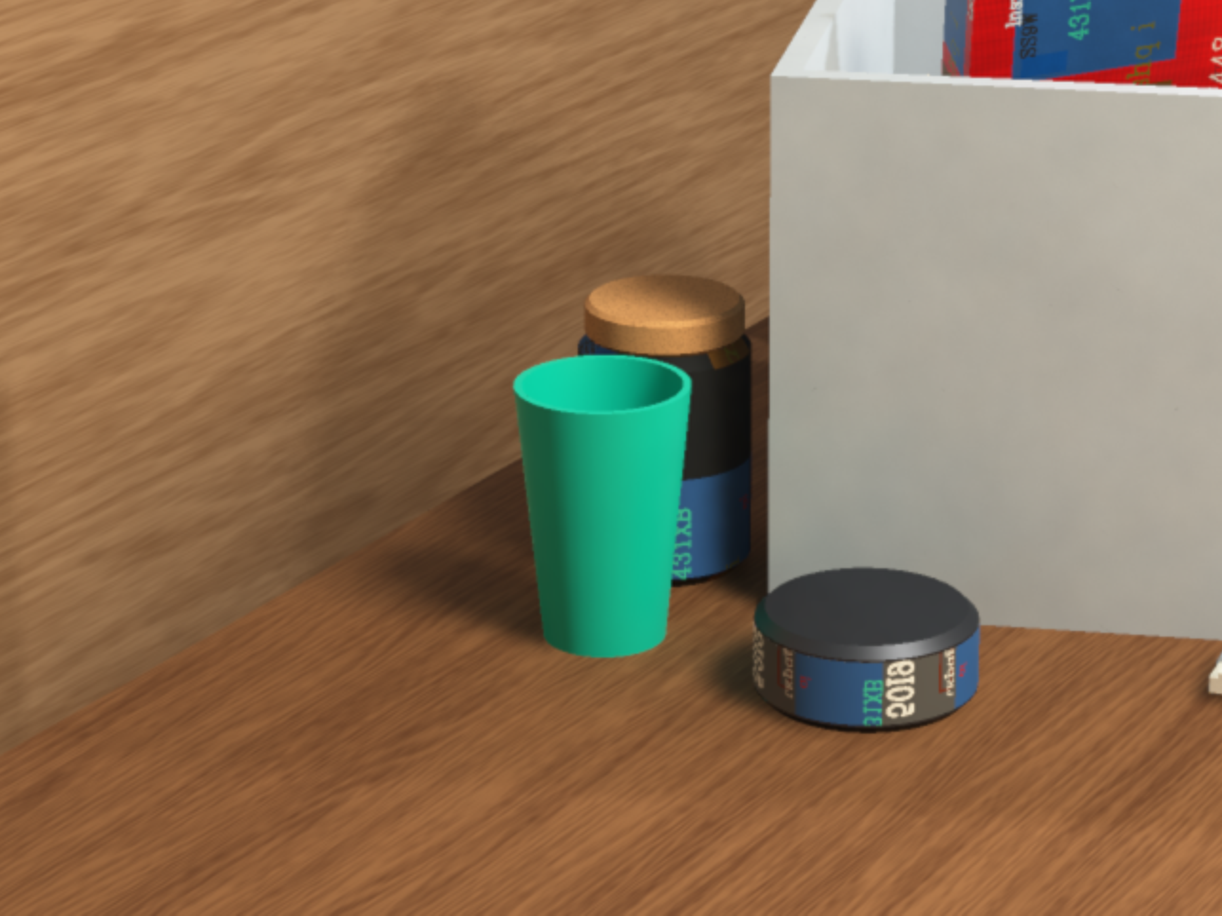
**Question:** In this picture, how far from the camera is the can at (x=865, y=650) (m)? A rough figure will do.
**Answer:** 1.5 m

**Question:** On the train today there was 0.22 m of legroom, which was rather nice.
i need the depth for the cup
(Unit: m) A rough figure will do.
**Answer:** 1.6 m

